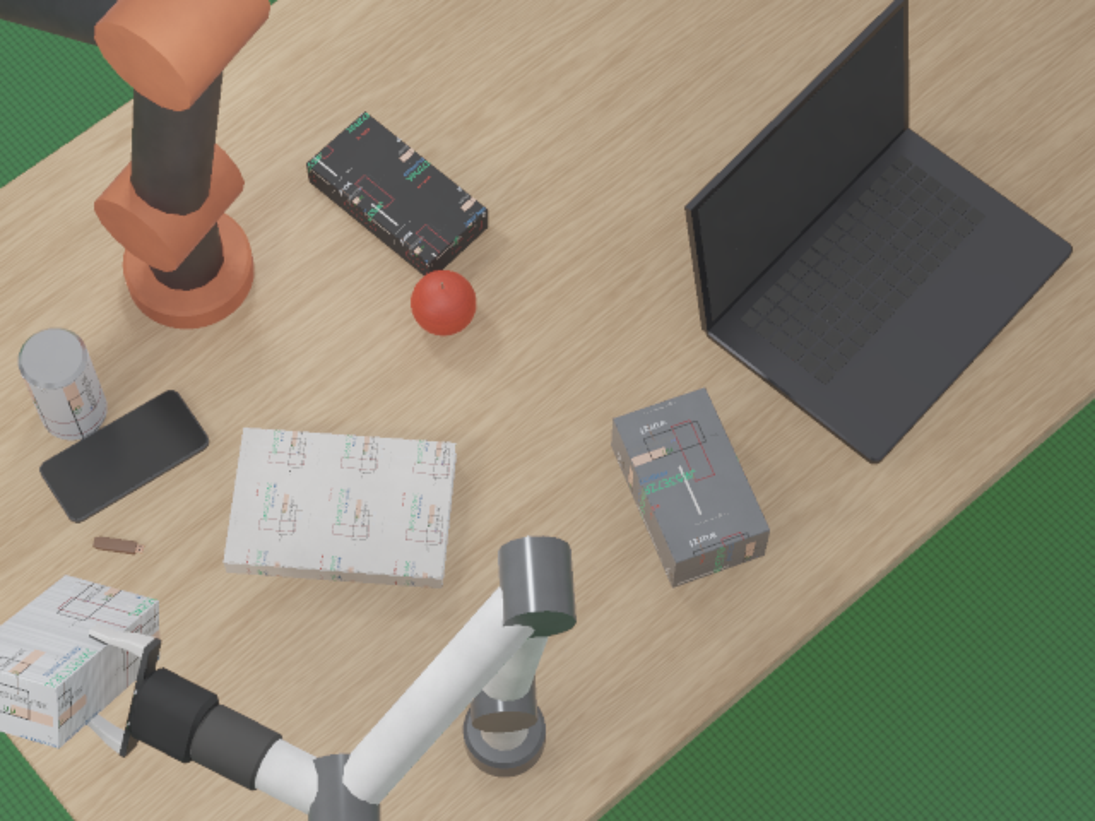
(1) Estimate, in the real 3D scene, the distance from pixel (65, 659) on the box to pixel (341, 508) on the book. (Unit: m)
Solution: approx. 0.42 meters
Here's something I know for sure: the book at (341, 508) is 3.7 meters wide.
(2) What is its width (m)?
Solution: That 3.7 meters doesn't fit this picture. I'd estimate 0.15 meters.
